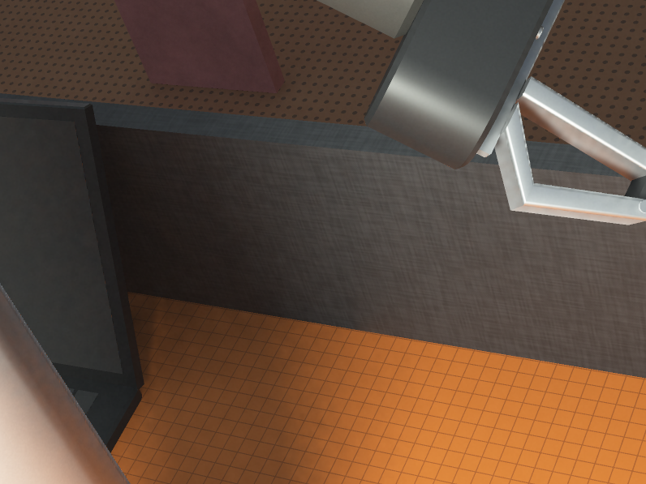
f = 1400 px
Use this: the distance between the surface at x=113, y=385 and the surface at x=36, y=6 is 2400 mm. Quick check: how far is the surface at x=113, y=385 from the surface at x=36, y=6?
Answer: 2400 mm
